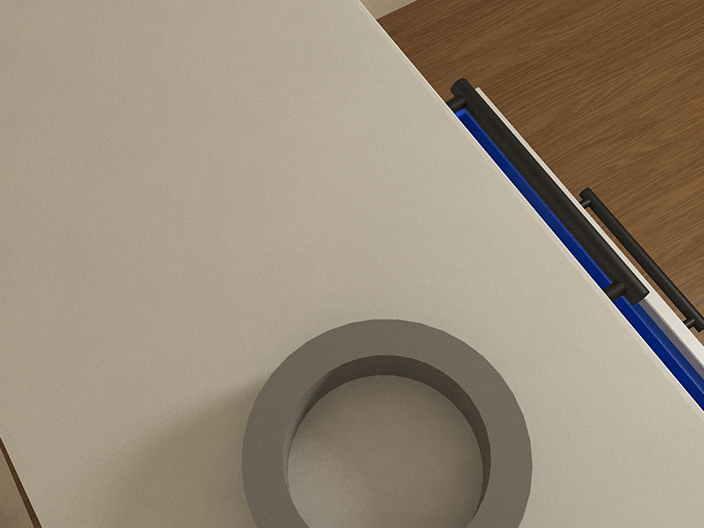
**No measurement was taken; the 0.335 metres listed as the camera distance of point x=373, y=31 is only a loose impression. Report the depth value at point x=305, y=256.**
0.376 metres.

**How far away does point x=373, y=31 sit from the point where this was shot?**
0.43 metres.

